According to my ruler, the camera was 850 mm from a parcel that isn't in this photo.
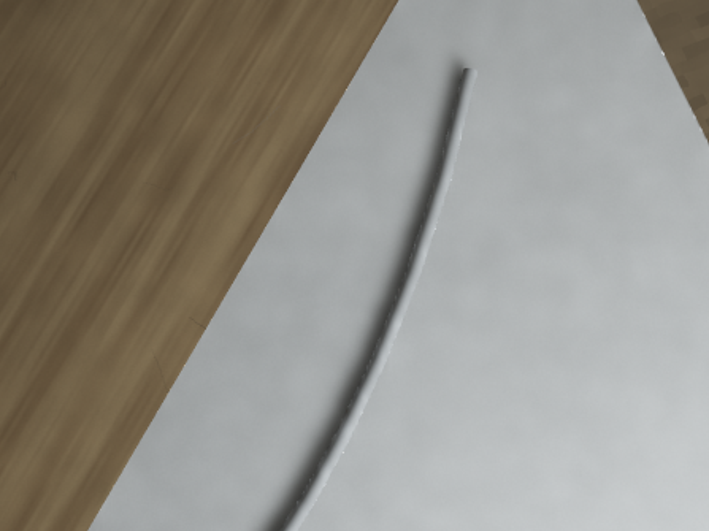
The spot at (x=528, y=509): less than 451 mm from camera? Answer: yes
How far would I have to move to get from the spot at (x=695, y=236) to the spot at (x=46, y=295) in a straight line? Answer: It's about 276 mm.
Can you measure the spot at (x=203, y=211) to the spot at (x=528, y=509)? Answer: I'd say 182 mm.
